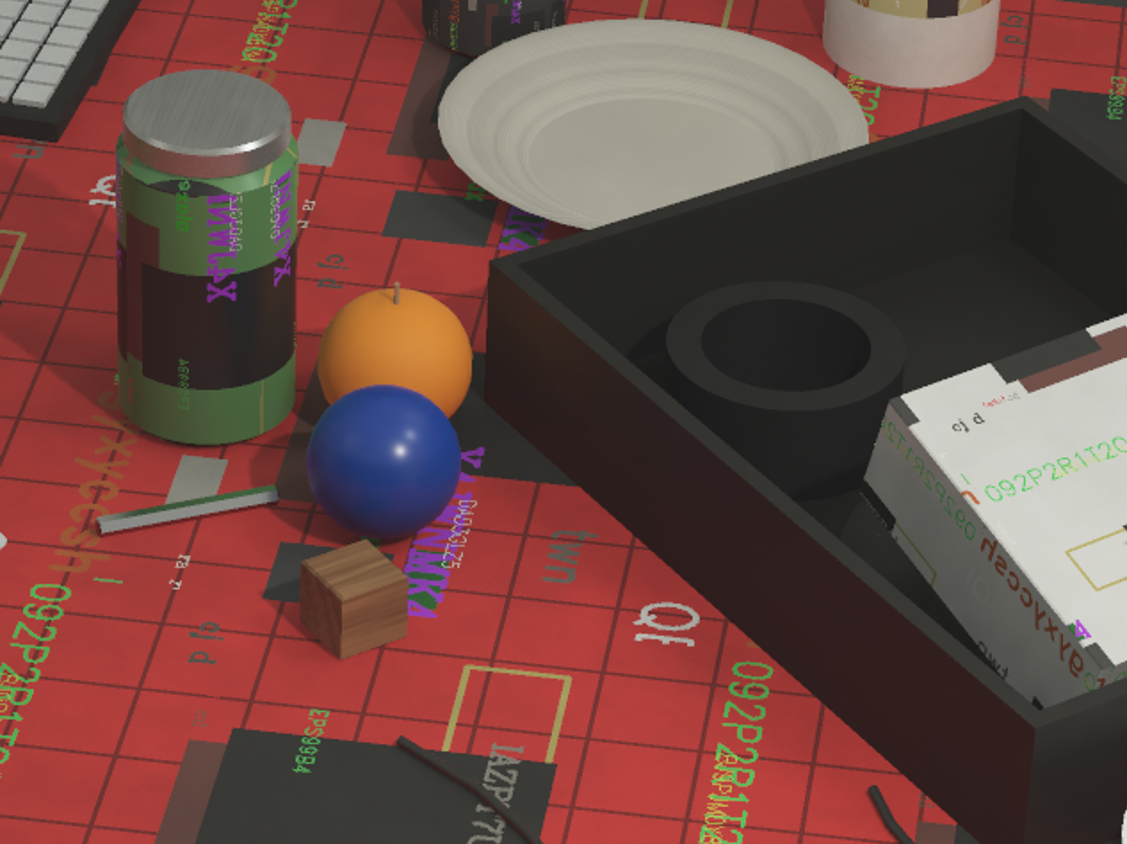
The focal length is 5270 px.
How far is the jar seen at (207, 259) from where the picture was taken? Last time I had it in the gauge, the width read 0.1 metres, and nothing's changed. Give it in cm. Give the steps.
Physical span = 10.0 cm (from the question)
Edges: (118, 259), (296, 259)
Apparent span = 296 - 118 = 178 px
Depth = focal length * physical span / apparent span = 5270 * 10.0 / 178 = 296.1 cm
